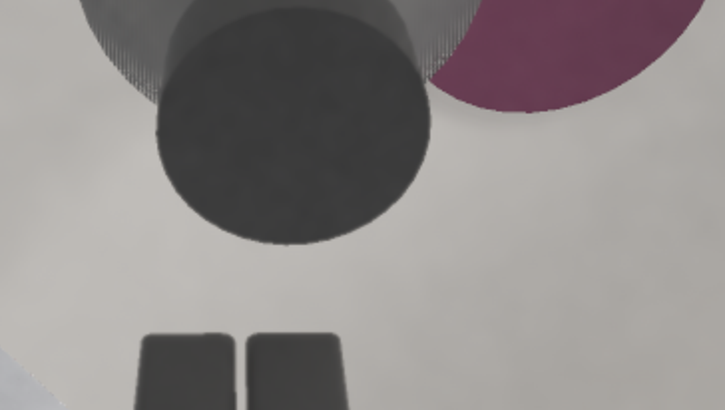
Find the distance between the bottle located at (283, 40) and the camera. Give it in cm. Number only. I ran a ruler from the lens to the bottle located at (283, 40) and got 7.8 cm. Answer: 7.8
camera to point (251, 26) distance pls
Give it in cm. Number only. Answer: 7.7
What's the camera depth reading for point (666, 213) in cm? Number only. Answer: 26.2
